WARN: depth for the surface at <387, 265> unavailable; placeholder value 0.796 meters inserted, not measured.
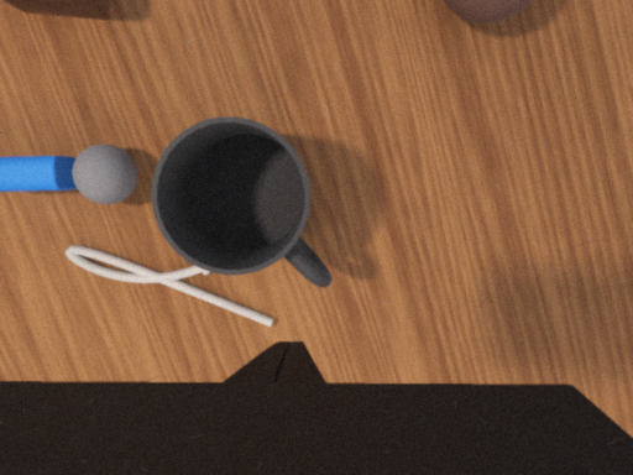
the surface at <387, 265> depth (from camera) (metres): 0.335
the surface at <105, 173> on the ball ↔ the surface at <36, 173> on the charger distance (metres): 0.046
